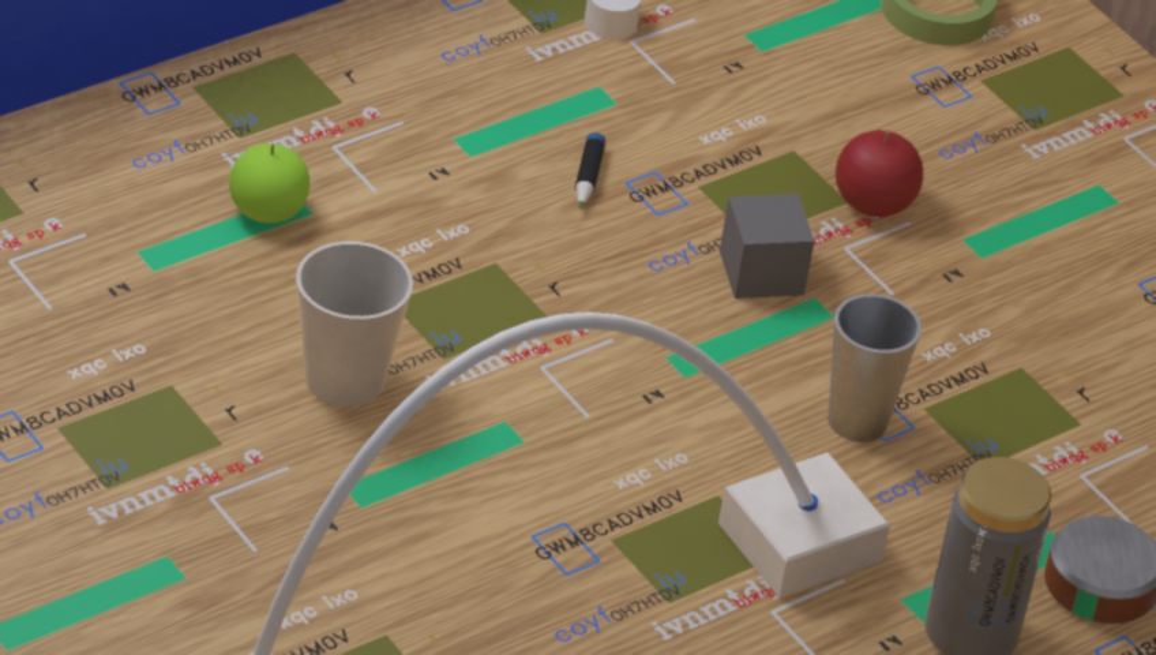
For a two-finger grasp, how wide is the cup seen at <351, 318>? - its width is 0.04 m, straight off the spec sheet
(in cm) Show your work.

Physical size ≈ 4.0 cm (given)
Answer: 4.0 cm
